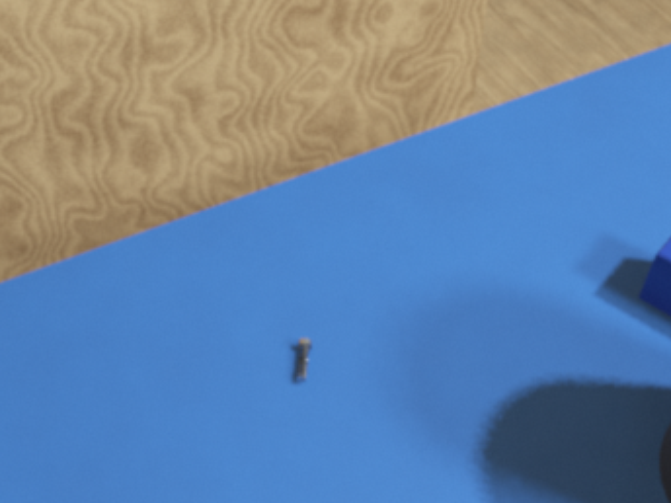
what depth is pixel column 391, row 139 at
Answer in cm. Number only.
86.3

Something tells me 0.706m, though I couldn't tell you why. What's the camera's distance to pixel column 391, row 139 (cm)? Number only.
86.3

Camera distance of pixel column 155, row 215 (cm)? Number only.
78.8

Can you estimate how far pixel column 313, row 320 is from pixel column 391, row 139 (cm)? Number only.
51

